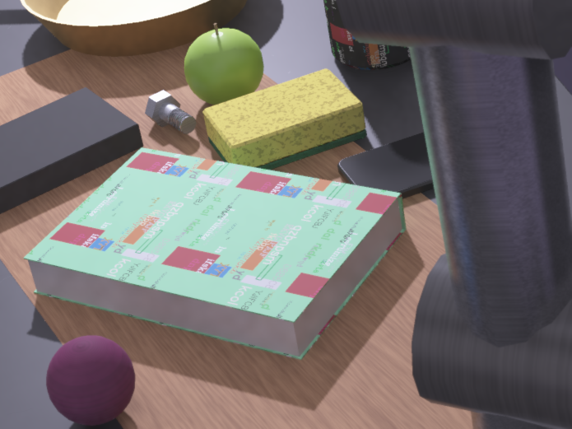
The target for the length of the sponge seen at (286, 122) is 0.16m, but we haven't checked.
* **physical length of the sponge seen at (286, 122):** 0.12m
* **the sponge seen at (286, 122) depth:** 1.22m
